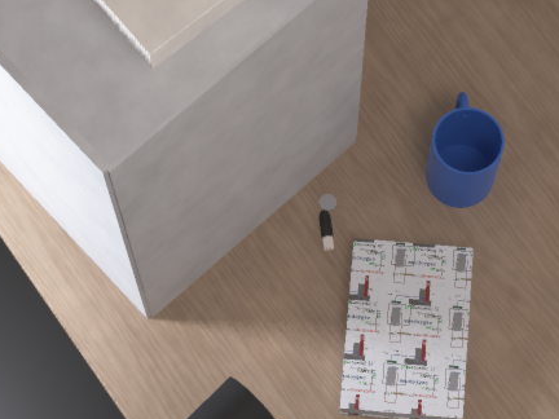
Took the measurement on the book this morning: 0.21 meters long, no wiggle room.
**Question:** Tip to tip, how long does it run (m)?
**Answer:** 0.21 meters

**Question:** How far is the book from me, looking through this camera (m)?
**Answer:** 2.07 meters

